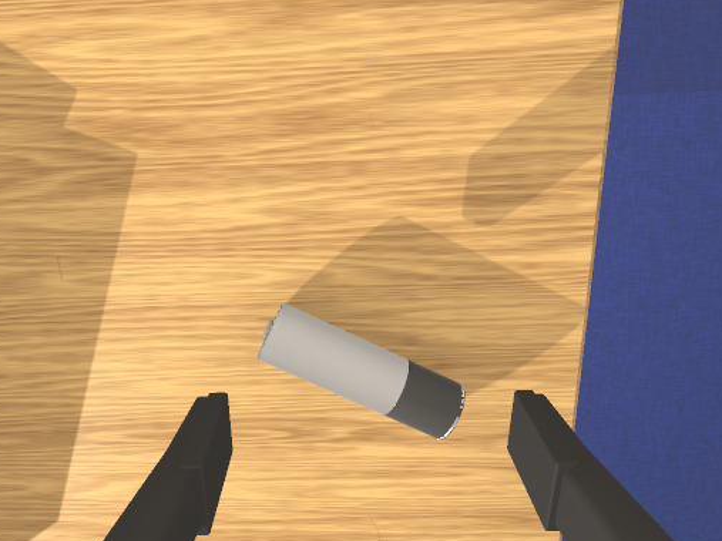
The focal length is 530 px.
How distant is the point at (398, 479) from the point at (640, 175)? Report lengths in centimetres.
108.3 cm

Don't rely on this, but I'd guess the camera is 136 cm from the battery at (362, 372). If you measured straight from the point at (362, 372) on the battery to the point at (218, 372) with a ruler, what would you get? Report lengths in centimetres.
5.8 cm

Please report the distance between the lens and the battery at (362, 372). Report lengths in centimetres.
17.4 cm

